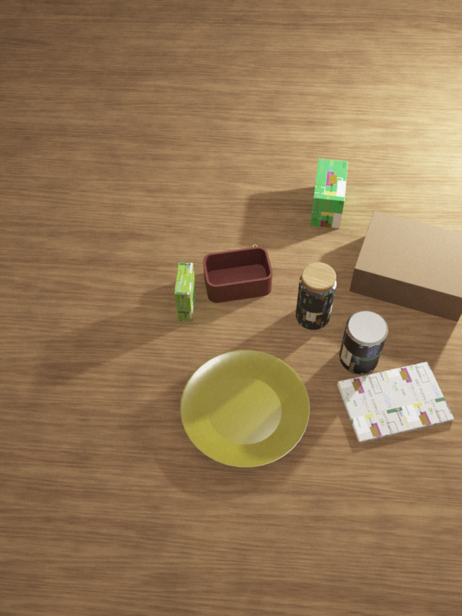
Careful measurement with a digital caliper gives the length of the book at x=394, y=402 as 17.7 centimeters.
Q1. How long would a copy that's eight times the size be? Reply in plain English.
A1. It works out to 141.6 centimeters.

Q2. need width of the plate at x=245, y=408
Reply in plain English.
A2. The plate at x=245, y=408 measures 22.9 centimeters across.

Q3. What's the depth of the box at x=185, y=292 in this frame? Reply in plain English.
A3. Measured from the camera, the box at x=185, y=292 is 124 centimeters away.

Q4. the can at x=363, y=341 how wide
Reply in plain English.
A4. In reality, the can at x=363, y=341 is 7 centimeters wide.

